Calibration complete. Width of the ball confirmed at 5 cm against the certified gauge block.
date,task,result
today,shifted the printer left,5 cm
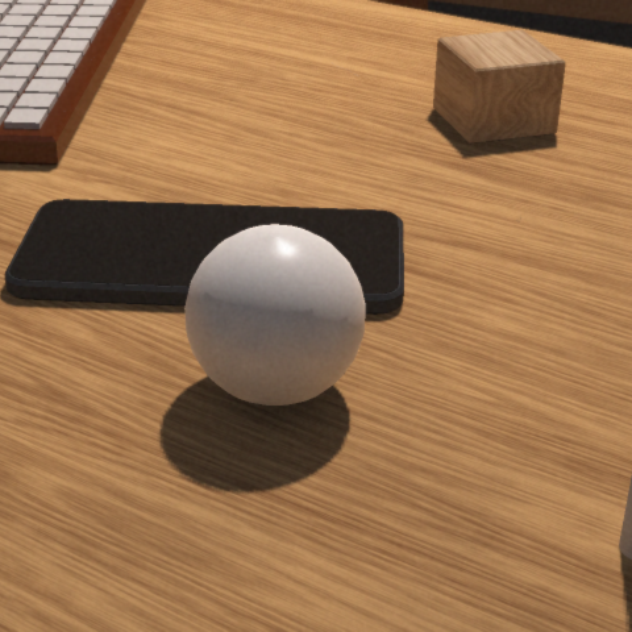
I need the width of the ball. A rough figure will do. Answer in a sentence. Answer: The stated value is 5 cm.
